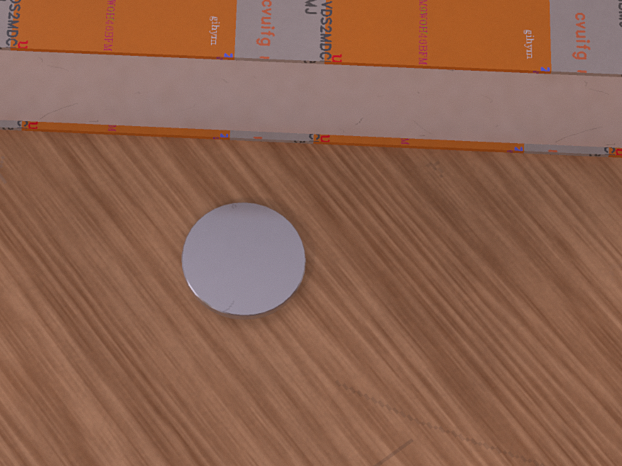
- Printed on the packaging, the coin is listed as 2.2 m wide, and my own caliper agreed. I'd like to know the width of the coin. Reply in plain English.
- It looks closer to 2.2 cm, so I'd double-check that 2.2 m.
